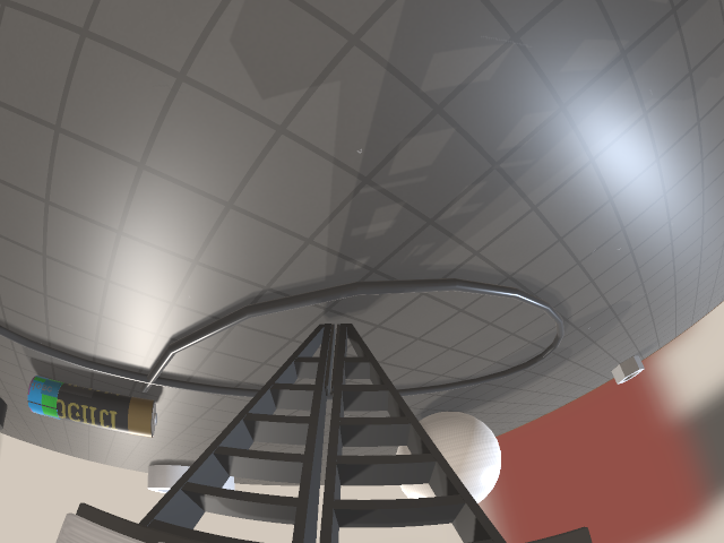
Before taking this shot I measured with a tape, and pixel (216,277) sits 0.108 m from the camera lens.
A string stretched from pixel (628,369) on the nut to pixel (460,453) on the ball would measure 0.239 m.
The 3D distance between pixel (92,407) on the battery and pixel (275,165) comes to 0.185 m.
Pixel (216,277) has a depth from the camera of 0.108 m.
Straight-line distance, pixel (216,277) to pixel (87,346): 0.092 m.
